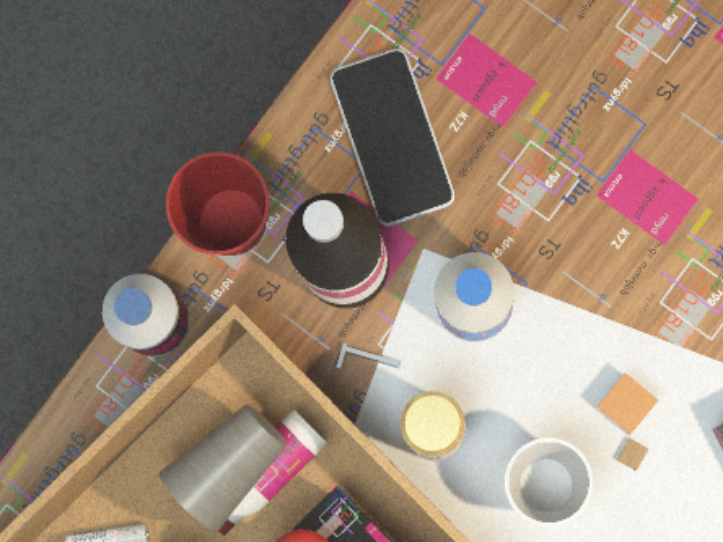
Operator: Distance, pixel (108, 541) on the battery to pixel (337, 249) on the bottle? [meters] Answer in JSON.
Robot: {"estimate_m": 0.37}
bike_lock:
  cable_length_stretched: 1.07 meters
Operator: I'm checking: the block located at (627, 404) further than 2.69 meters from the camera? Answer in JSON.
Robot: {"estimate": false}
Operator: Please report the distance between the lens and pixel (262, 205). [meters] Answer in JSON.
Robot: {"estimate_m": 2.07}
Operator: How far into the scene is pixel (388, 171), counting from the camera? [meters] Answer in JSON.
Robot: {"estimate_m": 2.11}
